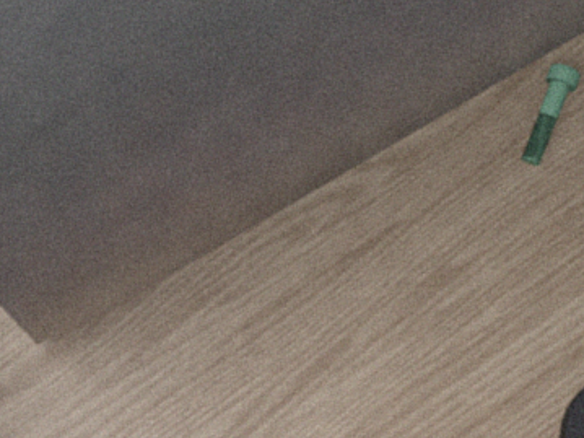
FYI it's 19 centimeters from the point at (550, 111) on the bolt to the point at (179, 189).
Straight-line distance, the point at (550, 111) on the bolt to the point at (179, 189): 19 centimeters.
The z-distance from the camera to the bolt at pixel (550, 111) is 69 centimeters.
